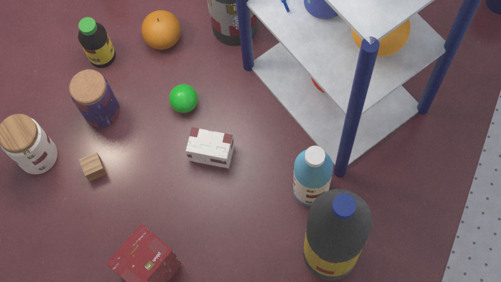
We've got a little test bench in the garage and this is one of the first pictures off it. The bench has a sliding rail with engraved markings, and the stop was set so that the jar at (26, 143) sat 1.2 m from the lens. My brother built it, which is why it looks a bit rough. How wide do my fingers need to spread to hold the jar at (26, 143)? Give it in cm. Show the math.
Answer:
Distance = 120.0 cm (given)
Edges: (12, 158), (42, 129)
Size in the image = √((42 − 12)² + (158 − 129)²) = 42 px
Focal length ≈ 740 px
Real size = distance × size in the image / focal length = 120.0 × 42 / 740 = 6.8 cm
